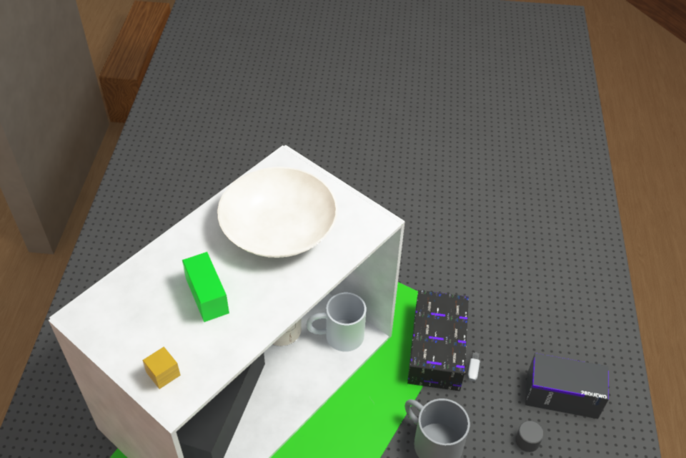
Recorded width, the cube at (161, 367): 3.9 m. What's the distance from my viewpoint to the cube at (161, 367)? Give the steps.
3.9 m can't be right, so I'll go by the picture.
True span ~ 3.9 cm
Opposite edges: (148, 376), (174, 359)
Span in the image = sqrt((174 - 148)**2 + (376 - 359)**2) = 31 px
Focal length ~ 800 px
Depth = focal length * true span / span in the image = 800 * 3.9 / 31 = 100.6 cm
